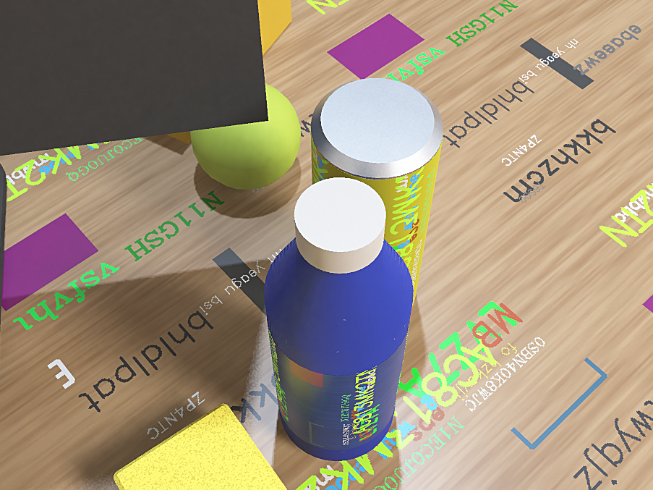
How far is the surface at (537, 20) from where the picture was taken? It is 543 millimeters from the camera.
543 millimeters
